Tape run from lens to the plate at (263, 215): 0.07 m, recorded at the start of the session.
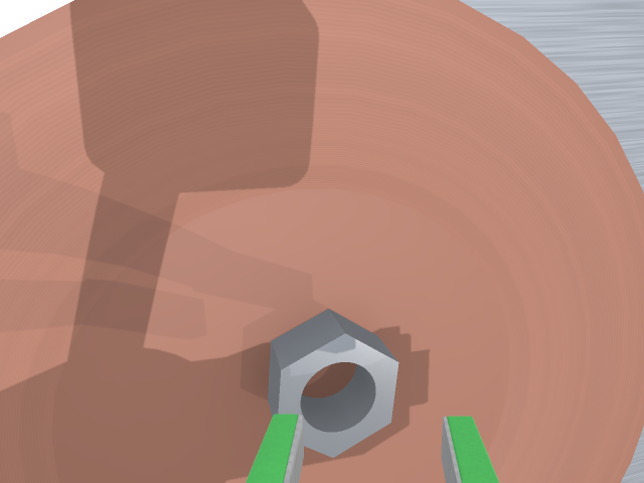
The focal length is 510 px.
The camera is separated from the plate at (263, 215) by 0.07 m.
